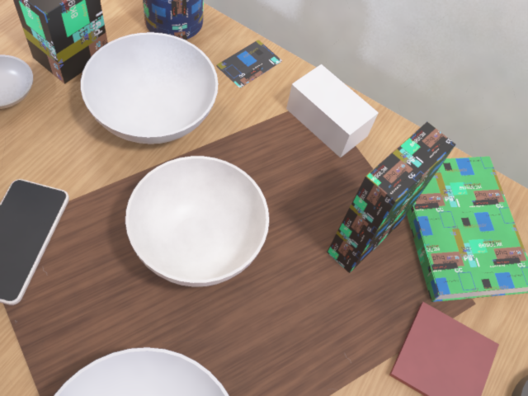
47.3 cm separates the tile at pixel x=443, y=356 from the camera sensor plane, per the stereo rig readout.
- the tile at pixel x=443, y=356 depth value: 47.3 cm.
